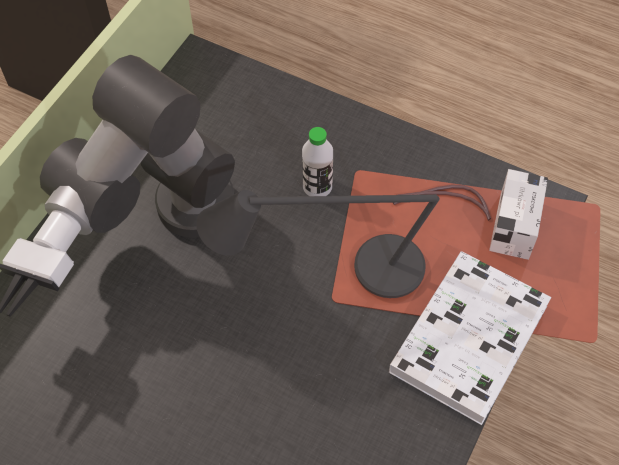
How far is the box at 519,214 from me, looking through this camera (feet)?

5.3ft

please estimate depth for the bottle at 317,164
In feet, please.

5.4ft

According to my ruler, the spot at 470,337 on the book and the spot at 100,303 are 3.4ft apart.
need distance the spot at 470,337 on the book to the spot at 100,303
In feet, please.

3.4ft

